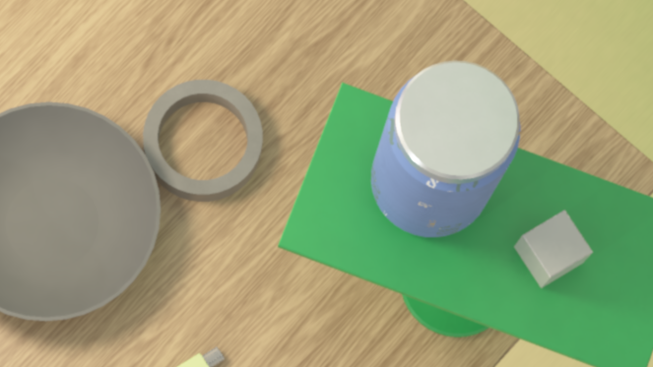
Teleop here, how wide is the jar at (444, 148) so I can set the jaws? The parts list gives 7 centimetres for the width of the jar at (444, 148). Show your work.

True size = 7.0 cm (given)
Answer: 7.0 cm
